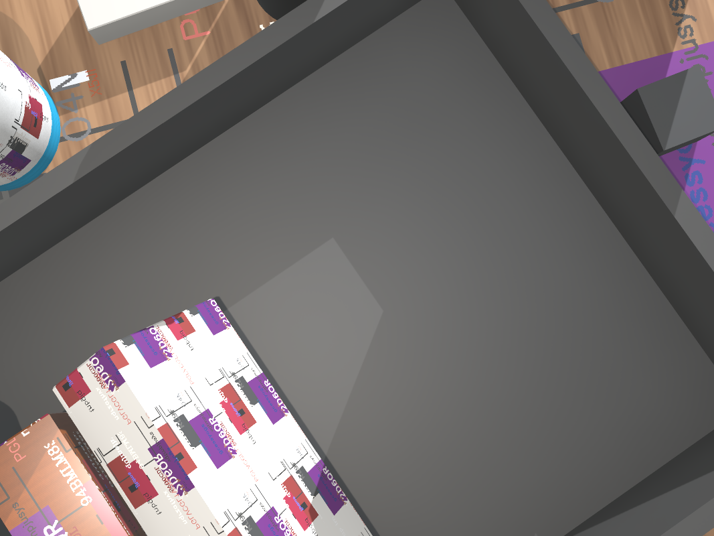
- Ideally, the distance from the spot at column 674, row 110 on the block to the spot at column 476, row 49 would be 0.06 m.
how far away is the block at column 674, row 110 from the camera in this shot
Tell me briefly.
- The block at column 674, row 110 sits about 0.44 m away.
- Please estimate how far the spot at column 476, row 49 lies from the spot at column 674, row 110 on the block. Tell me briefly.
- Roughly 0.11 m.
